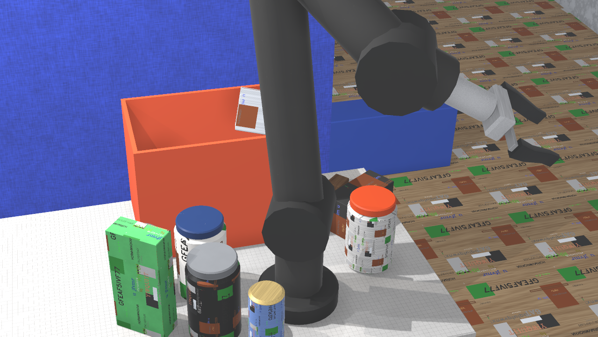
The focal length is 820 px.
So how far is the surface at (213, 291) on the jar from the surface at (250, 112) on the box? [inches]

14 in.

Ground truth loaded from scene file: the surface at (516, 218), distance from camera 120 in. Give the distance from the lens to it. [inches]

120 in.

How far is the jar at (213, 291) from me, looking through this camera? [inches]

47 in.

